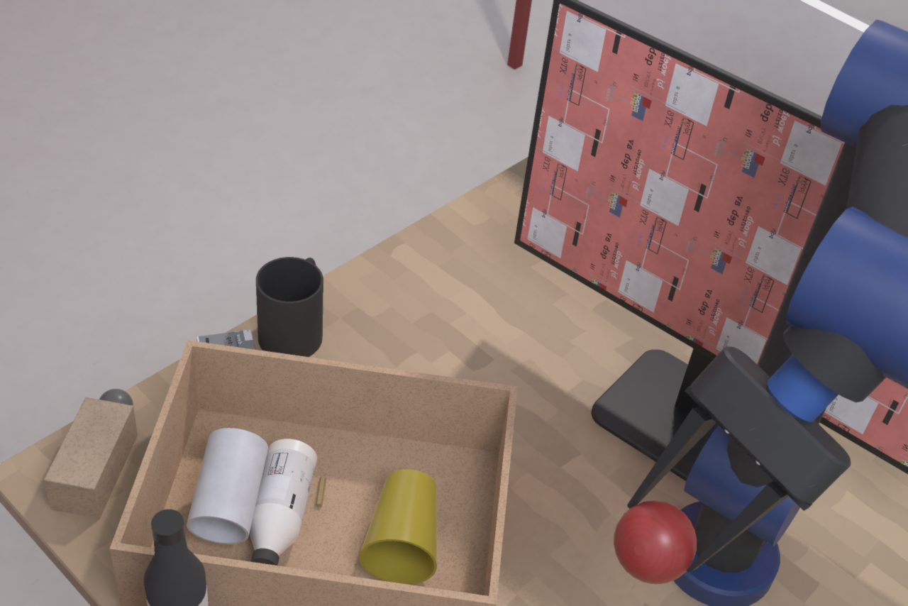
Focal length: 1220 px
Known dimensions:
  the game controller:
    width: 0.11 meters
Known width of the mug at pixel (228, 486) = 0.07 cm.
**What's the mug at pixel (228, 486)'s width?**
I think there's been a mix-up: it looks like 0.07 meters, not 0.07 cm.

